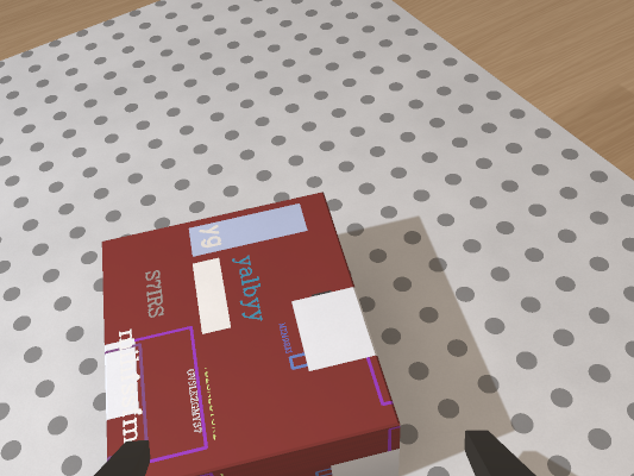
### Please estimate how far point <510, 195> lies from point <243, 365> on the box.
7.1 in

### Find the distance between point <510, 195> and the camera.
13.7 in

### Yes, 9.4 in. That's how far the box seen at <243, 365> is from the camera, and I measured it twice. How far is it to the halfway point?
4.7 in

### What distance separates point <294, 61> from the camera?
17.2 in

